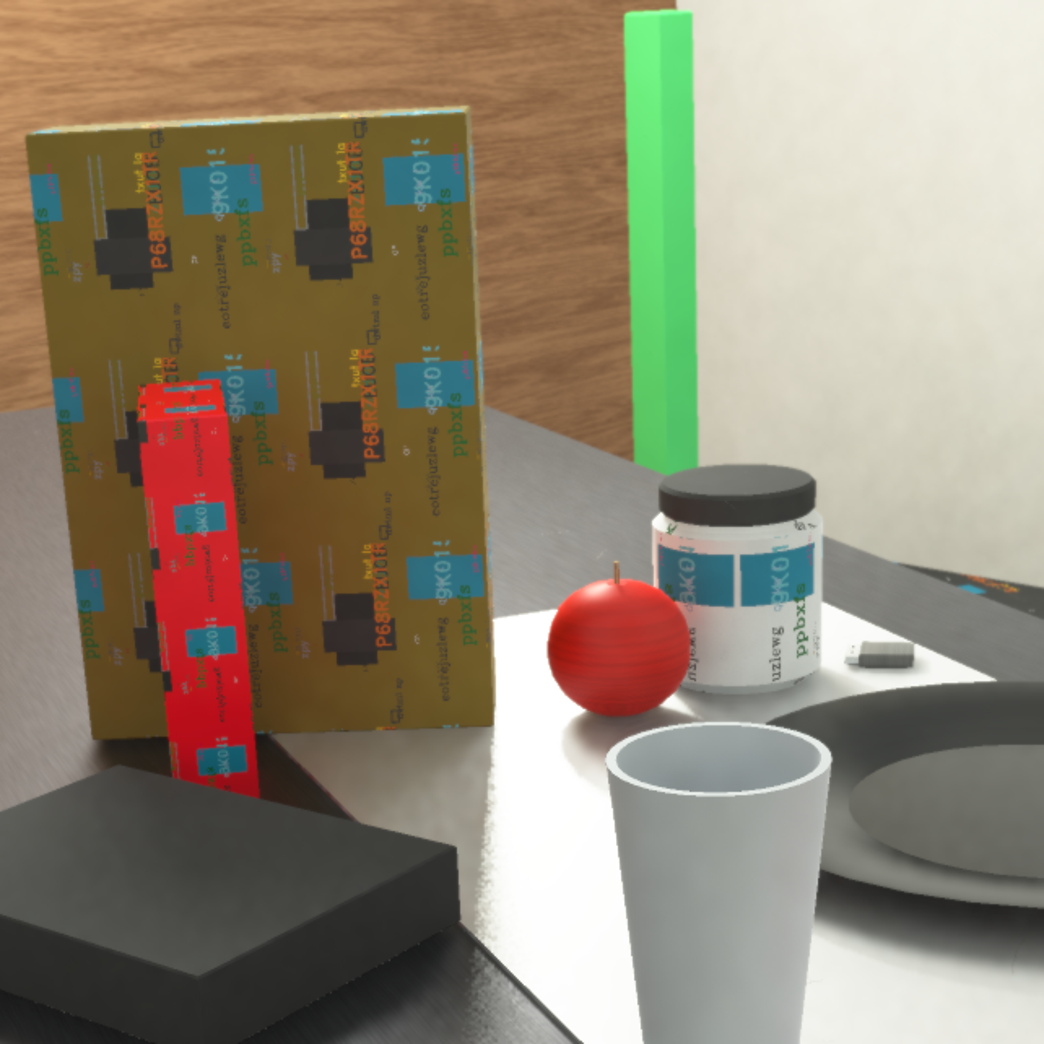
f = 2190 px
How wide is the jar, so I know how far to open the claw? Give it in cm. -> 7.9 cm.
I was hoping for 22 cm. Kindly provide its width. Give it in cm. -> 7.9 cm.
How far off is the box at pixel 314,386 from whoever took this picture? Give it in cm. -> 96.6 cm.
